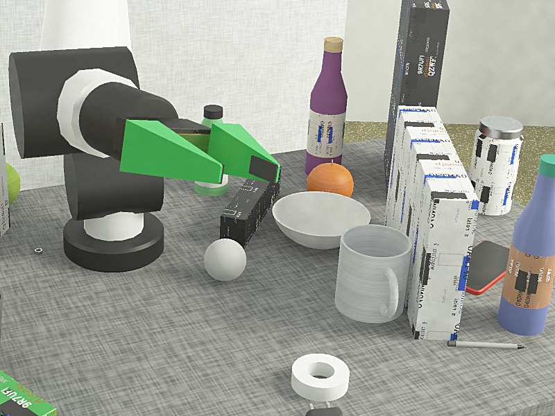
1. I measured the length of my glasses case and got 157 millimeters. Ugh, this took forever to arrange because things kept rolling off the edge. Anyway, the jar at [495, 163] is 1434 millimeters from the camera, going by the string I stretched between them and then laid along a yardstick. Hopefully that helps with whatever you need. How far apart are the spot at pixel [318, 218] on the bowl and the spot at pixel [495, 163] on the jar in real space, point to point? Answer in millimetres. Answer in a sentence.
The direct distance between the spot at pixel [318, 218] on the bowl and the spot at pixel [495, 163] on the jar works out to 272 millimeters.
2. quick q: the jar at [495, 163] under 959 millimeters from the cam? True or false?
False.
